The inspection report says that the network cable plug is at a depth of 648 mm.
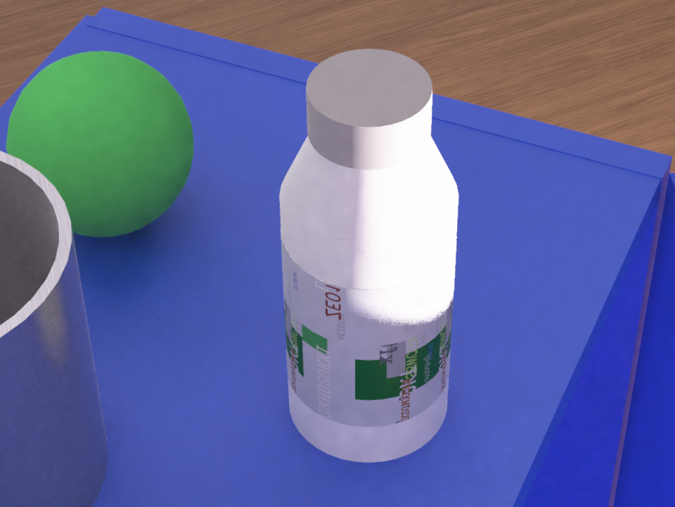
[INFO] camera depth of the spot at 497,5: 1605 mm
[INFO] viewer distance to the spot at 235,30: 1579 mm
